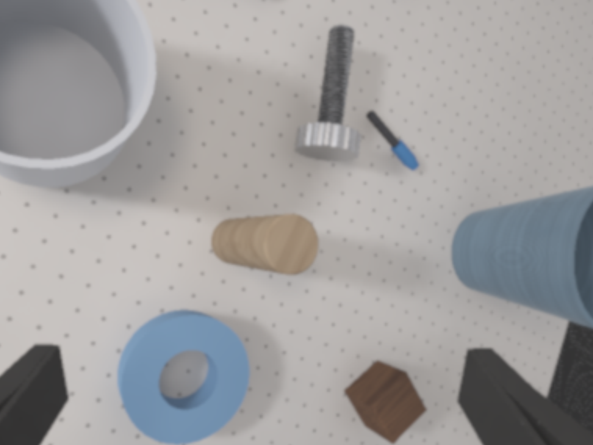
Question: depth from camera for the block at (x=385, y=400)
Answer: Approx. 28 cm.

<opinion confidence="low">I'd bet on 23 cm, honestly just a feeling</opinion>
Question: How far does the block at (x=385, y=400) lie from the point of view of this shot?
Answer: Approx. 28 cm.

